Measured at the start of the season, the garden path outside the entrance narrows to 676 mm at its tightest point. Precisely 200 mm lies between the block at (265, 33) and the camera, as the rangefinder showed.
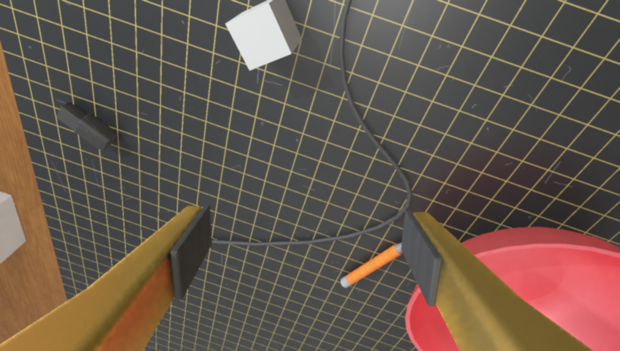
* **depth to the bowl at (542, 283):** 297 mm
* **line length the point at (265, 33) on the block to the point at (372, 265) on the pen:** 210 mm
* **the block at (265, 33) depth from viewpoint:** 200 mm
